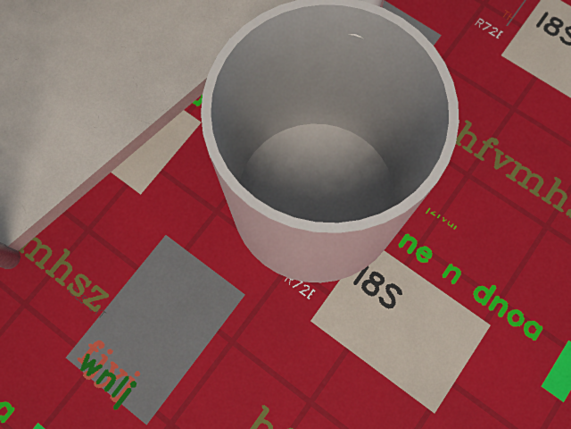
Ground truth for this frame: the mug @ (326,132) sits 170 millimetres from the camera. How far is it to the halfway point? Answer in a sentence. Going by the figure you gave, it's 85 millimetres.
